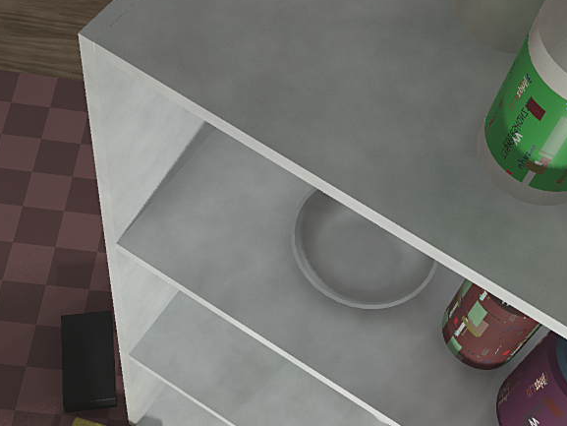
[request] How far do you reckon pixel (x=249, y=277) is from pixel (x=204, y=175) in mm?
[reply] 96mm.
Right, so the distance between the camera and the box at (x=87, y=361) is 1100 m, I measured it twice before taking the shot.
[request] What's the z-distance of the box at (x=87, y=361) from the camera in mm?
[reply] It looks closer to 1143mm, so I'd double-check that 1100 m.
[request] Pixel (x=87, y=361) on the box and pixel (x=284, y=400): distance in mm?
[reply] 327mm.
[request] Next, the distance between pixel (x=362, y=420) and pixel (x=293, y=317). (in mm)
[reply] 259mm.
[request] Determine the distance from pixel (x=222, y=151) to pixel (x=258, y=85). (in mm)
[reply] 265mm.
